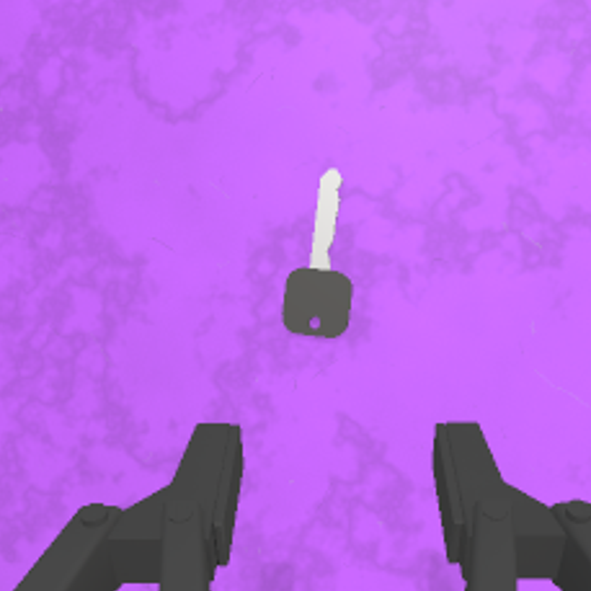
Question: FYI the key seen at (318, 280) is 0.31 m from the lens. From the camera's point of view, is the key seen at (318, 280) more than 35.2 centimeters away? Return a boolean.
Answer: false

